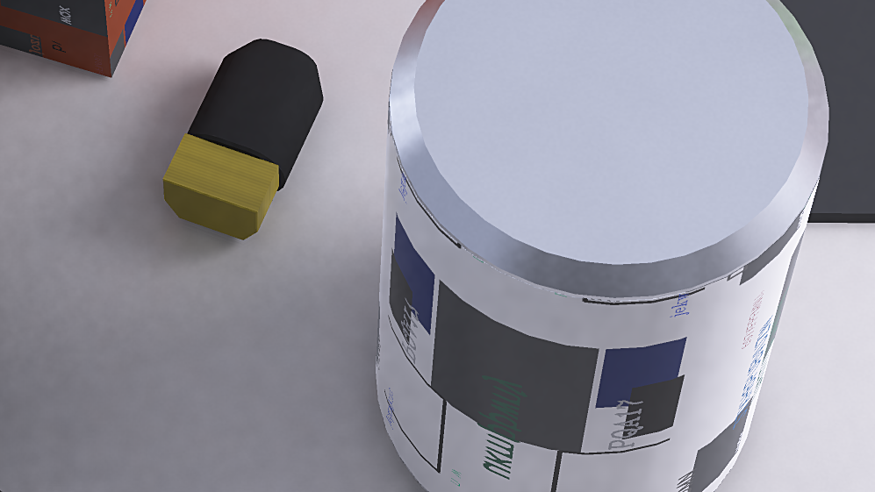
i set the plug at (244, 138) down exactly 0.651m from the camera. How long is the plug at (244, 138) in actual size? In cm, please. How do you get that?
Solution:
Depth = 65.1 cm (from the question)
Endpoints: (202, 226), (289, 47)
Apparent size = √((289 − 202)² + (226 − 47)²) = 199 px
Focal length ≈ 3220 px
Physical size = depth × apparent size / focal length = 65.1 × 199 / 3220 = 4.0 cm
